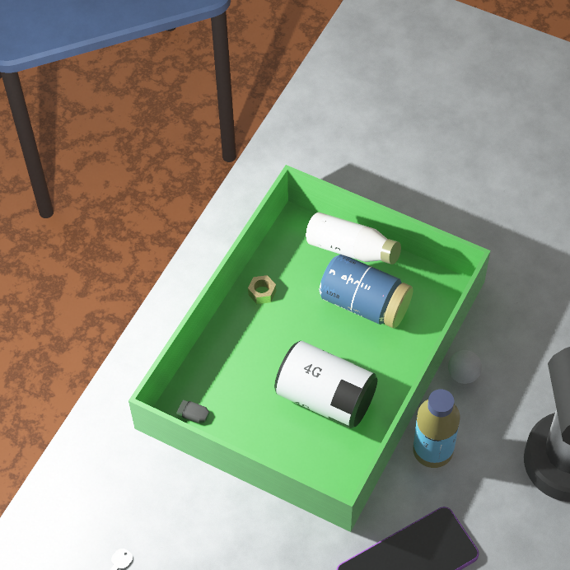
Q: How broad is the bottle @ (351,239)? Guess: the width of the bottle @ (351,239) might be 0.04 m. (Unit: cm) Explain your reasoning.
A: Depth ≈ 182.9 cm
Opposite edges: (348, 256), (358, 224)
Apparent size = sqrt((358 - 348)^2 + (256 - 224)^2) = 34 px
Focal length ≈ 1430 px
True size = depth * apparent size / focal length = 182.9 * 34 / 1430 = 4.3 cm
